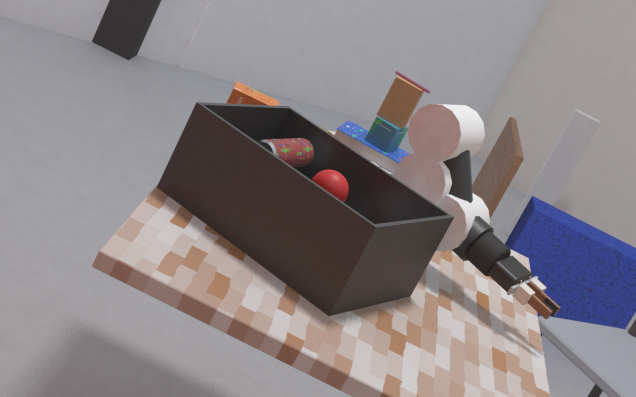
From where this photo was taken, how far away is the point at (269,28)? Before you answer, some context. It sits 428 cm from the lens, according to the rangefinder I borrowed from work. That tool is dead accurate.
428 cm
